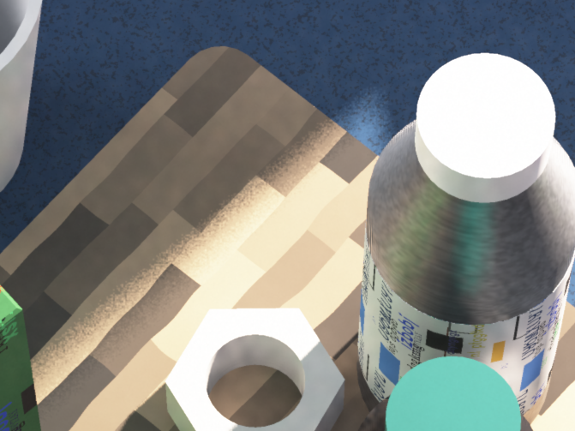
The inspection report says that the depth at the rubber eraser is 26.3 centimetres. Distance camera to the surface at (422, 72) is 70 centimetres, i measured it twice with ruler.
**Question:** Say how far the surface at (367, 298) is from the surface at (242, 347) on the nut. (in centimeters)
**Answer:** I get 4.2 centimetres.

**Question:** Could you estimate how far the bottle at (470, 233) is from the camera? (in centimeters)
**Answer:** 59 centimetres.

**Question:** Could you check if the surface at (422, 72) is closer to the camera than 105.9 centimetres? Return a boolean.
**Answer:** true

